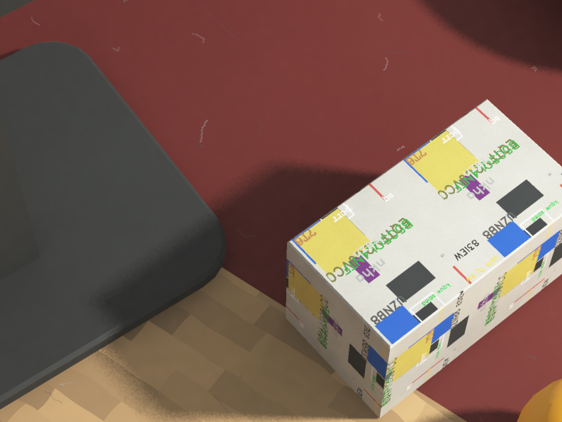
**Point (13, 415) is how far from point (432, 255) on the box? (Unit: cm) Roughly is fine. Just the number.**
21

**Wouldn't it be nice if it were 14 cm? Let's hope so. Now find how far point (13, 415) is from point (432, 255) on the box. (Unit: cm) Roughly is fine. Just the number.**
21

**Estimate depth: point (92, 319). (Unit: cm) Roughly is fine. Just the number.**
69

